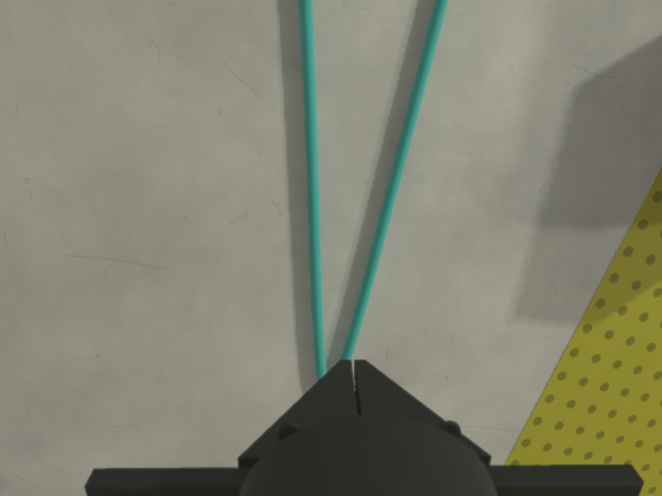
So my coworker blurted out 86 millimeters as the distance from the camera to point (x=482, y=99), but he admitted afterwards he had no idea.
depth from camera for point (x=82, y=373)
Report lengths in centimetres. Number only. 22.4
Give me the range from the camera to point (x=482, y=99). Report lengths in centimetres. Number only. 21.7
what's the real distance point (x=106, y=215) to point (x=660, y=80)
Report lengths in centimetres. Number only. 25.8
